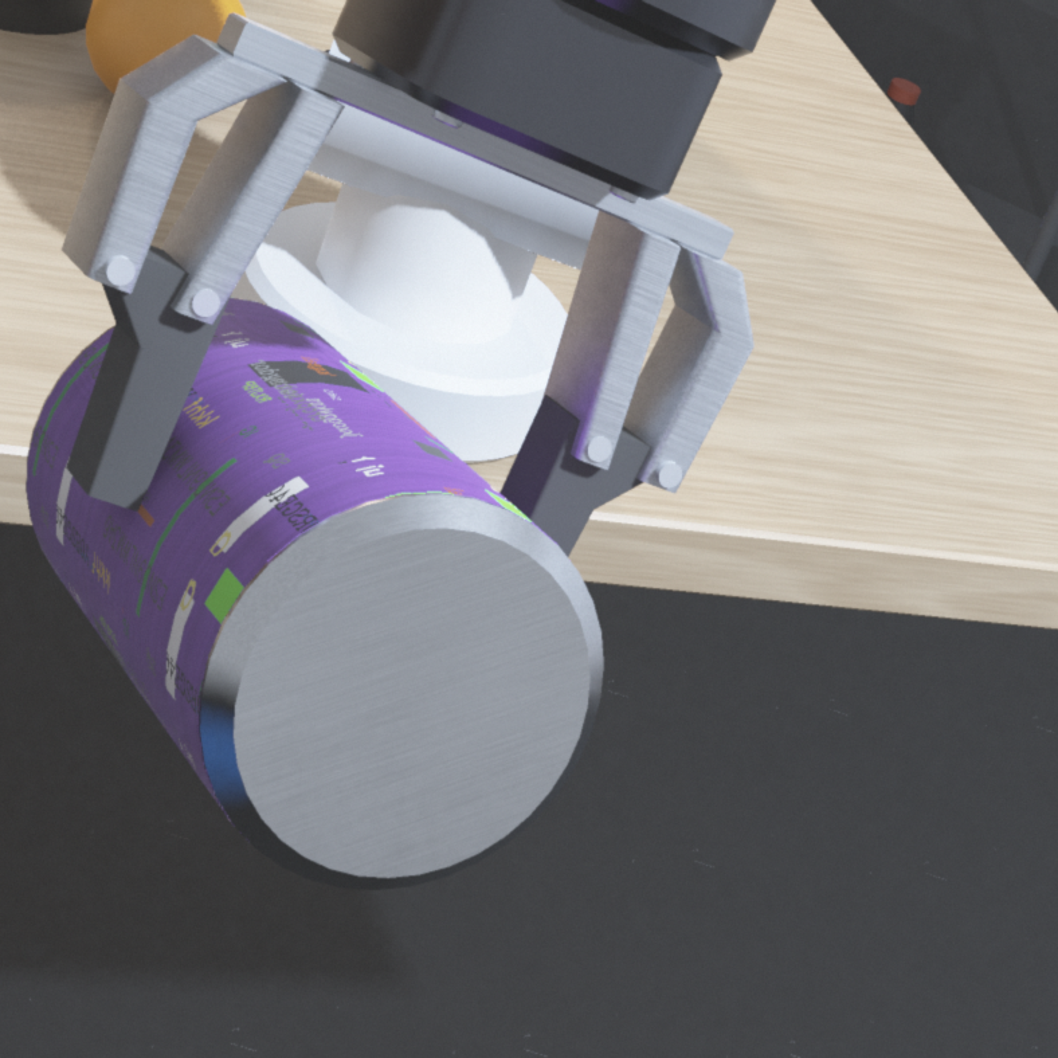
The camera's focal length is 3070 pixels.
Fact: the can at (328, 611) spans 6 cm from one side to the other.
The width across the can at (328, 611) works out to 6 cm.
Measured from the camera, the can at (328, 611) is 43 cm away.
